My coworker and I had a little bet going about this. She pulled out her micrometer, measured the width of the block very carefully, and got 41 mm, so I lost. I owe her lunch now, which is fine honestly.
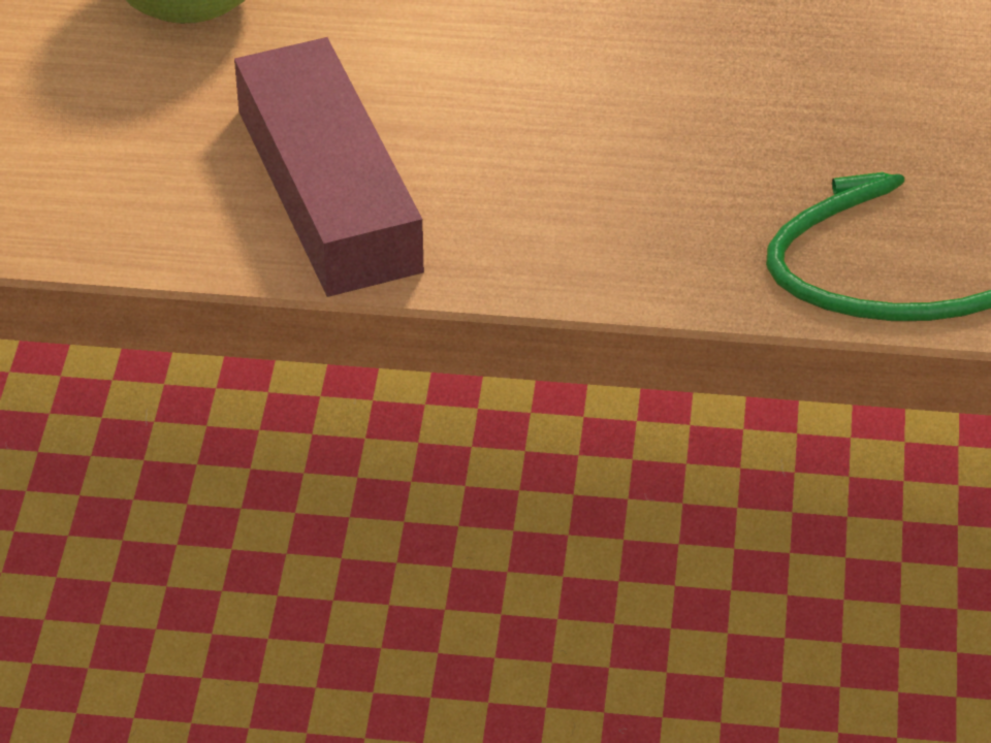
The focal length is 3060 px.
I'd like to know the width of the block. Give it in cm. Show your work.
True span ~ 4.1 cm (your figure)
Answer: 4.1 cm
